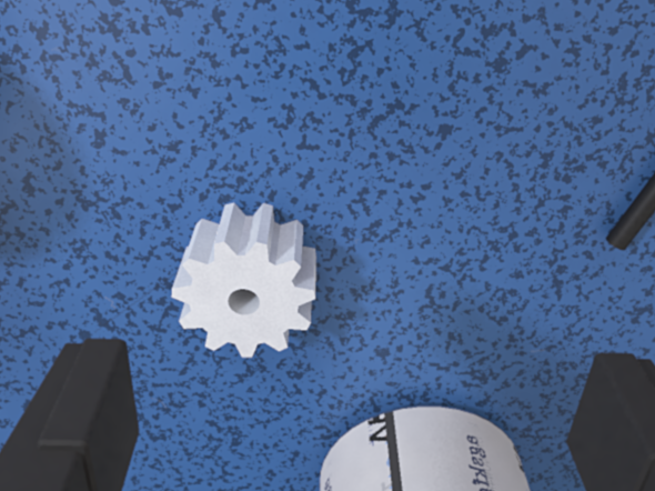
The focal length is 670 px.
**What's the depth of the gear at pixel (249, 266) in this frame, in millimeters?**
179 mm.

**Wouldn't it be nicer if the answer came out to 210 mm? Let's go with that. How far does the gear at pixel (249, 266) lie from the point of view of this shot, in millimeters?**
179 mm.

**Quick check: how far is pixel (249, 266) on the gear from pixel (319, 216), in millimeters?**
29 mm.

